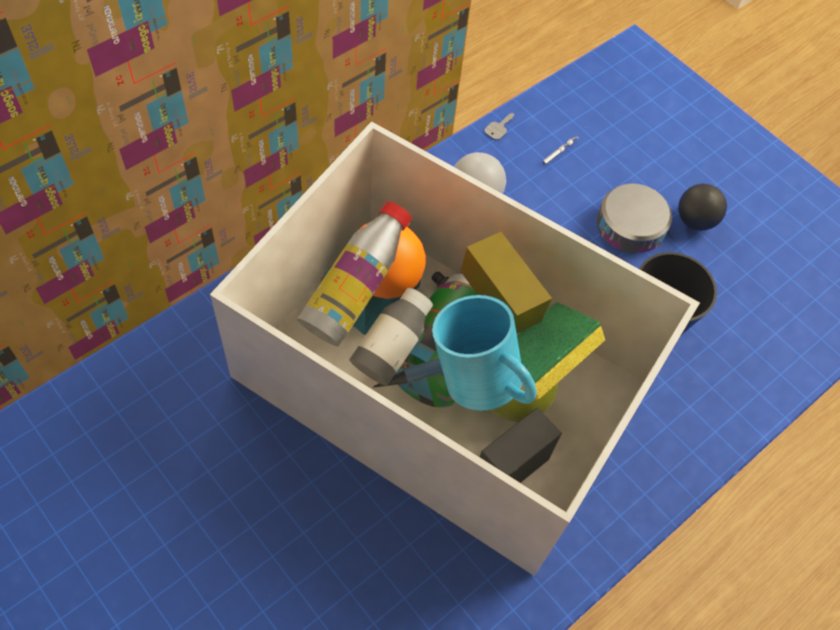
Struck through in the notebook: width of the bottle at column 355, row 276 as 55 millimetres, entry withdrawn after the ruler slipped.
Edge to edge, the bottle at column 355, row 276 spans 45 millimetres.
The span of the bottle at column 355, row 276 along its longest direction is 149 millimetres.
